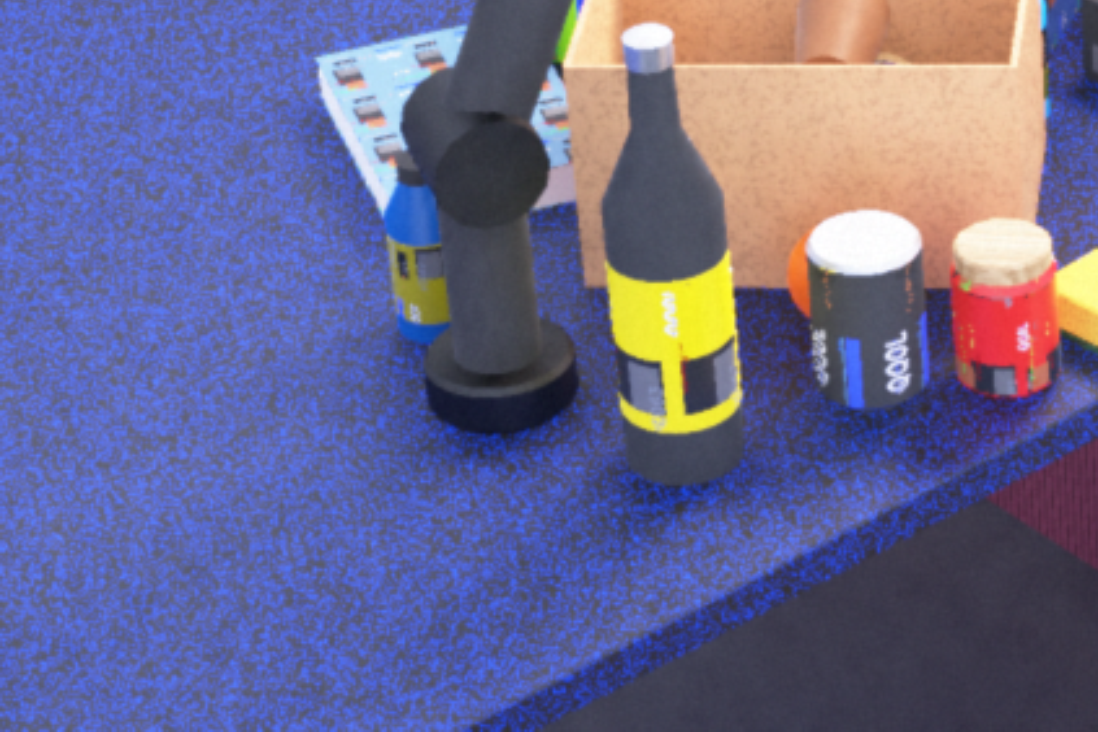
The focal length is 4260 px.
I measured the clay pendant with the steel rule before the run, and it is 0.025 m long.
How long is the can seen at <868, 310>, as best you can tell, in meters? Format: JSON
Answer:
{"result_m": 0.13}
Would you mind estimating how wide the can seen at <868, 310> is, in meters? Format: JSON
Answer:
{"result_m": 0.07}
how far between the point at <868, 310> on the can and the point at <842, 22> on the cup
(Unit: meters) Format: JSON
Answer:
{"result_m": 0.26}
